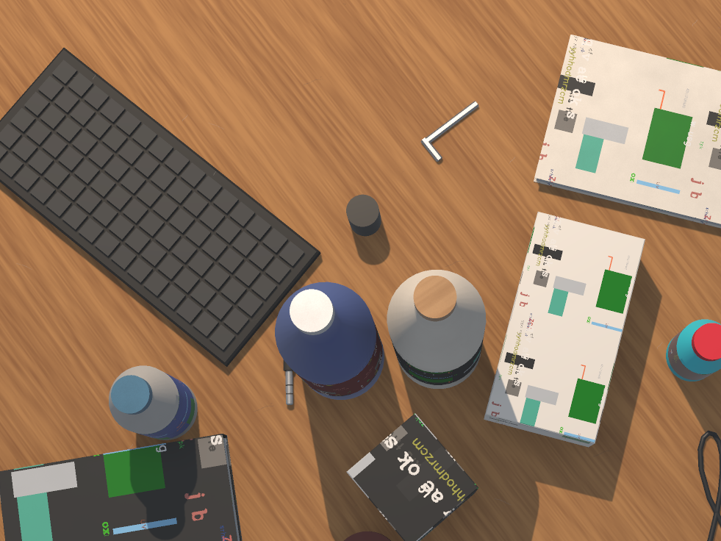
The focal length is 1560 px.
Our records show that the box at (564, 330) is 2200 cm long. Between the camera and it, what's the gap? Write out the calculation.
2200 cm can't be right, so I'll go by the picture.
Physical size: about 18.2 cm
Edge pixels: (538, 433), (592, 225)
Apparent size = sqrt((592 - 538)^2 + (433 - 225)^2) = 215 px
Depth = focal length * physical size / apparent size = 1560 * 18.2 / 215 = 132.1 cm
